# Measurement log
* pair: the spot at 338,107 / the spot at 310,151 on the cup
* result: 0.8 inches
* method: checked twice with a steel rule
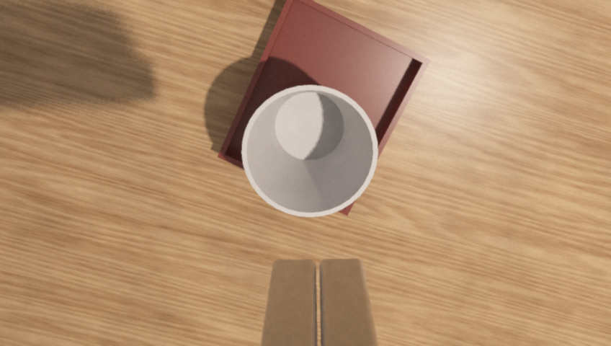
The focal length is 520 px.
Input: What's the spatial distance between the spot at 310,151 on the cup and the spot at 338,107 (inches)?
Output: 0.8 inches
